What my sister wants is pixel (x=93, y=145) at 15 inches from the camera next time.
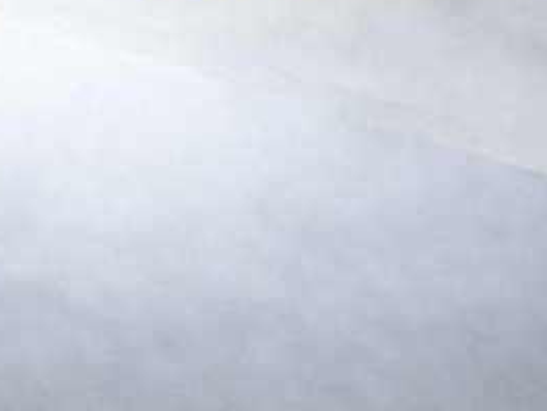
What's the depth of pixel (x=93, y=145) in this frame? It's about 38.2 inches away.
